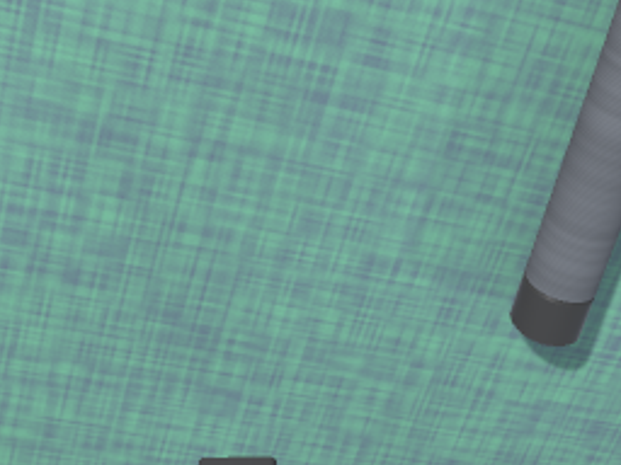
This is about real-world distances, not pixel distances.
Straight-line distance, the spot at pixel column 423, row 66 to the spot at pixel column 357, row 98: 0.014 meters.
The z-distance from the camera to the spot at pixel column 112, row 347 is 0.267 meters.
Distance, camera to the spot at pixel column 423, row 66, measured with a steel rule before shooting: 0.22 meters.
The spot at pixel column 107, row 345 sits 0.248 meters from the camera.
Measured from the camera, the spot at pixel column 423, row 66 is 0.22 meters away.
